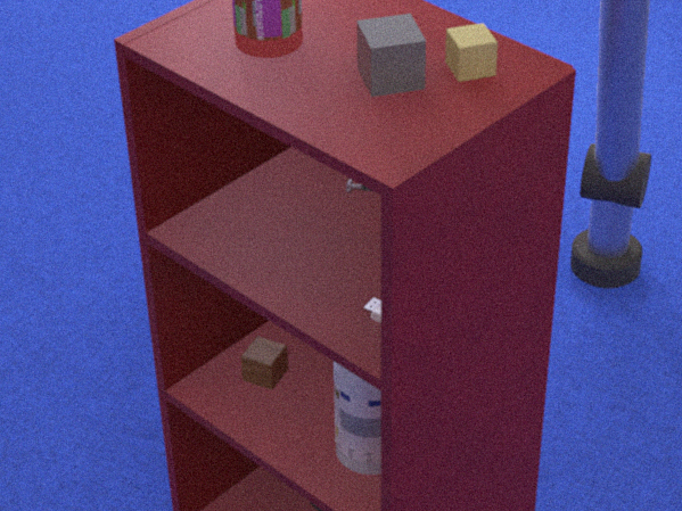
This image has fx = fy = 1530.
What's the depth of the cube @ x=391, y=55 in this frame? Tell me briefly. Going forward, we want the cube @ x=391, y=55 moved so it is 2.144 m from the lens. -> The depth is 1.078 m.
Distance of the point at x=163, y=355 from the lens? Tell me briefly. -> Approximately 1.359 m.
